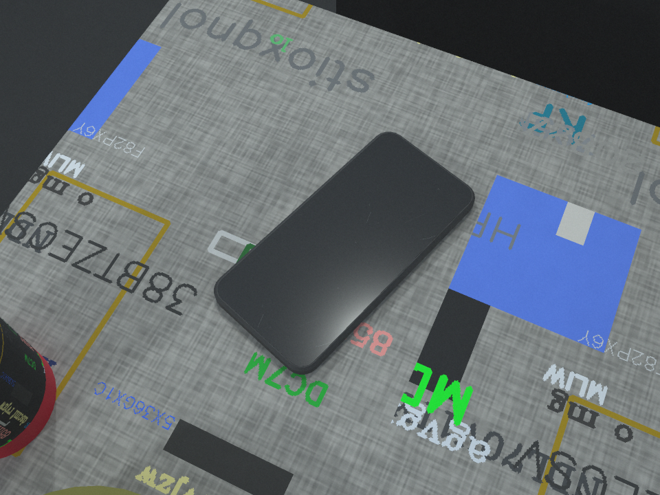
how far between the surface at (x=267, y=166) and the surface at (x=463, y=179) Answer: ~11.1 cm
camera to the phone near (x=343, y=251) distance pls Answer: ~37.5 cm
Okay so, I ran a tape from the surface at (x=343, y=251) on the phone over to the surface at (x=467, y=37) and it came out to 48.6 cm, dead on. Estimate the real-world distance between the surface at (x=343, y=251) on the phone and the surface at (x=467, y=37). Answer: 48.6 cm
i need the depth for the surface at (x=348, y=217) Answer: ~38.4 cm
